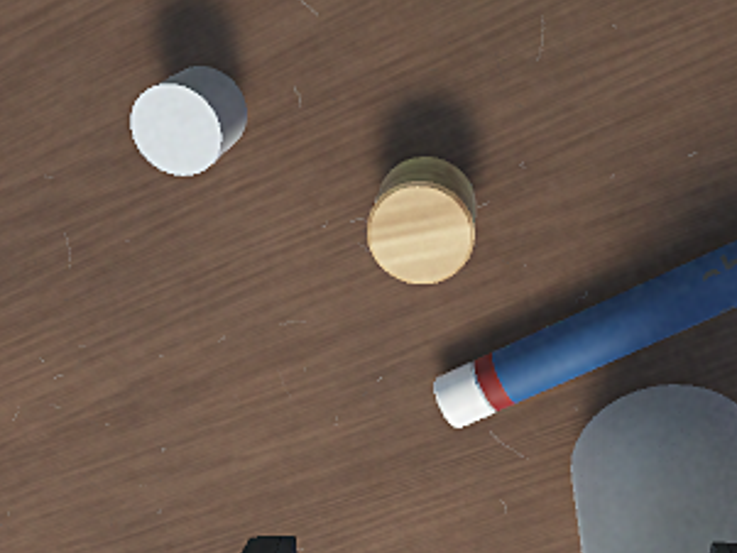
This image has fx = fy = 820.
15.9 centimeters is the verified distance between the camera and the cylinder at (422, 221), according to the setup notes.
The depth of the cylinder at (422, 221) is 15.9 centimeters.
